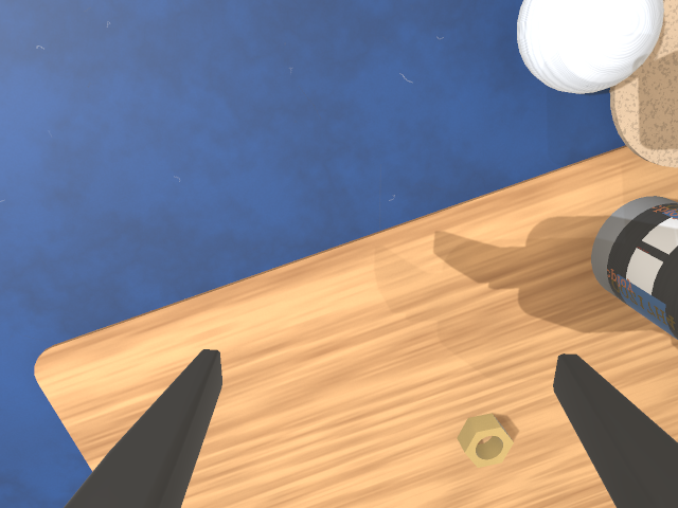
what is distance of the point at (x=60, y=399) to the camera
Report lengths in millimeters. 295
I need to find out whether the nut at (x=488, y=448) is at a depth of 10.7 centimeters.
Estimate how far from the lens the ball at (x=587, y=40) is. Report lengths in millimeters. 222
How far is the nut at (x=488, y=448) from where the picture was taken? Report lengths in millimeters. 343
